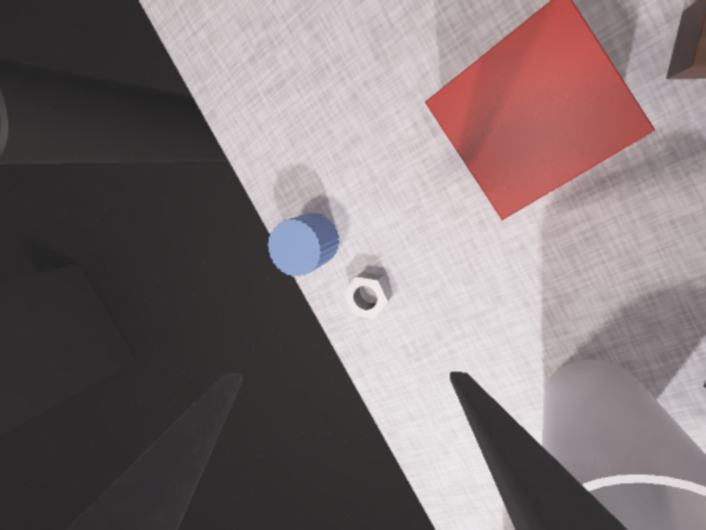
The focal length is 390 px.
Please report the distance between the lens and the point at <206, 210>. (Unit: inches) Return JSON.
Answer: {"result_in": 50.4}
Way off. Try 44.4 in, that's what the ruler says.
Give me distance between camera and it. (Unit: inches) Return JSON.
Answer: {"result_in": 44.4}
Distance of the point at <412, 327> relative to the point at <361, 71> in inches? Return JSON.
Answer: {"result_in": 5.6}
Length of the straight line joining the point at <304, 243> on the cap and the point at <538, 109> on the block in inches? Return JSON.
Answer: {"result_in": 4.8}
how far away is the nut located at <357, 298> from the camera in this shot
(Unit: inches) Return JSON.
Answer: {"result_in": 8.9}
